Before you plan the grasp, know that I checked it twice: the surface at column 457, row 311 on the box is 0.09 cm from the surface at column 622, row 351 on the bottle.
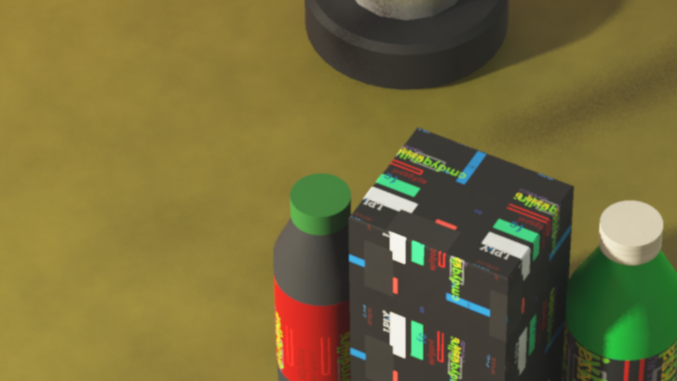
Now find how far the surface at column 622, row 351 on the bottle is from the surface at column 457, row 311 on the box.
It looks closer to 0.09 m, so I'd double-check that 0.09 cm.
